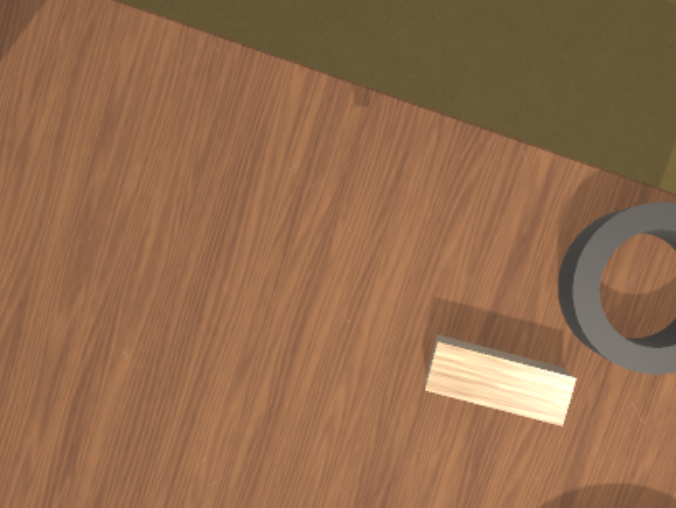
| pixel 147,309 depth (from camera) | 47.3 cm |
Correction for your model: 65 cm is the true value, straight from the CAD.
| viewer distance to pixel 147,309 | 65 cm |
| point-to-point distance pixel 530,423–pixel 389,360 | 15.5 cm |
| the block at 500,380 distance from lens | 54 cm |
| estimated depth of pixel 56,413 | 66.4 cm |
